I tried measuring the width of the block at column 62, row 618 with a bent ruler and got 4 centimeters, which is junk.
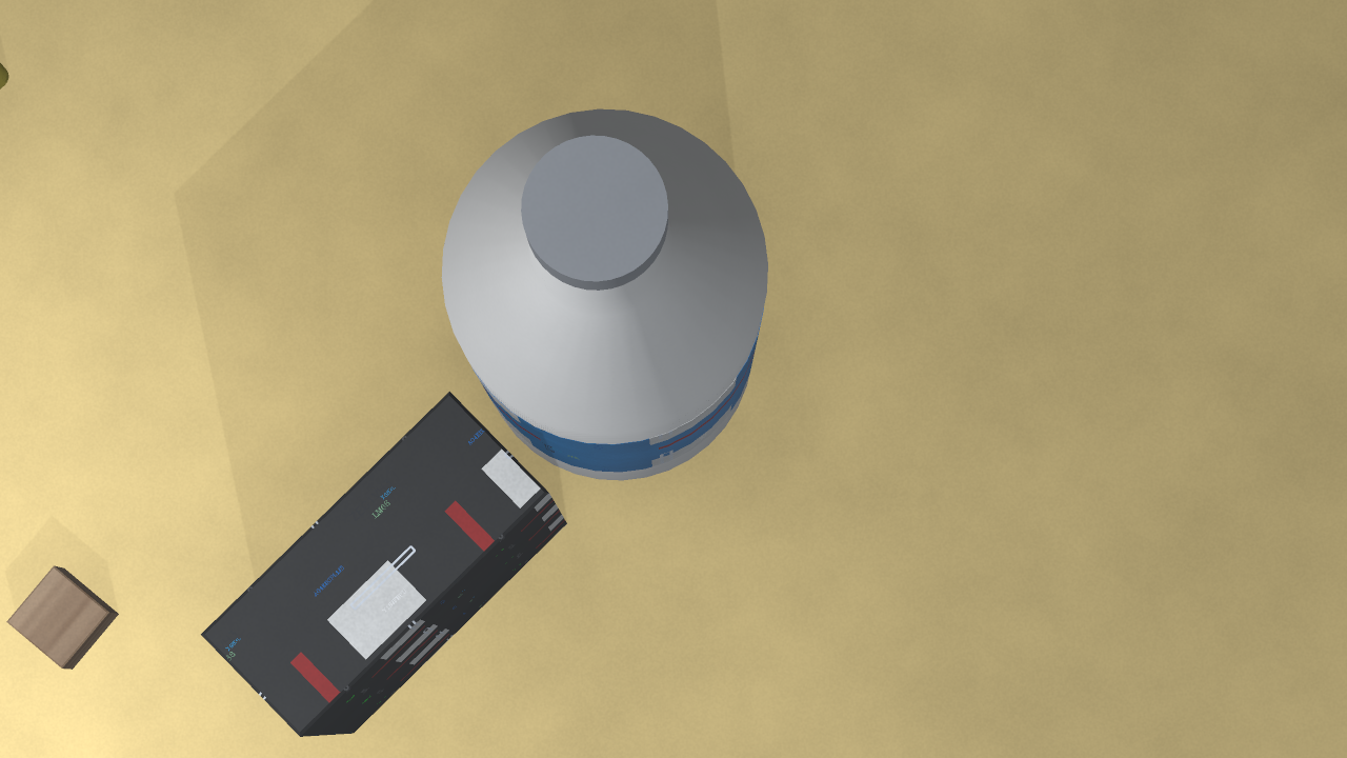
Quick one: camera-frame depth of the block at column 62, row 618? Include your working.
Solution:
Actual span ≈ 2.2 cm
Edges: (31, 591), (92, 643)
Apparent span = √((92 - 31)² + (643 - 591)²) = 80 px
Focal length ≈ 3980 px
Distance = focal length × actual span / apparent span = 3980 × 2.2 / 80 = 109.5 cm
